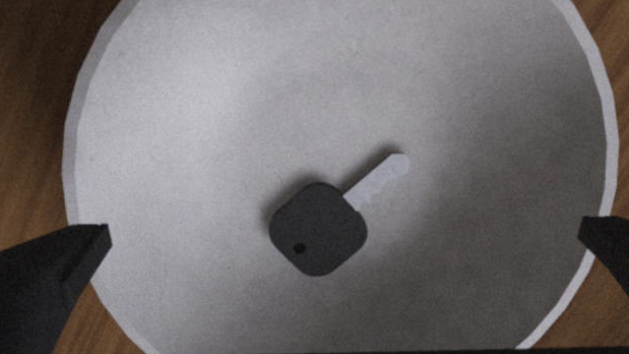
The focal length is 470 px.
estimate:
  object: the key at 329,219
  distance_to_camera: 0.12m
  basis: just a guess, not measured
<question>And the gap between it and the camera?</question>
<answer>Around 0.149m.</answer>
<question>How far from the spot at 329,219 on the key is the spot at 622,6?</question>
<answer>Around 0.11m.</answer>
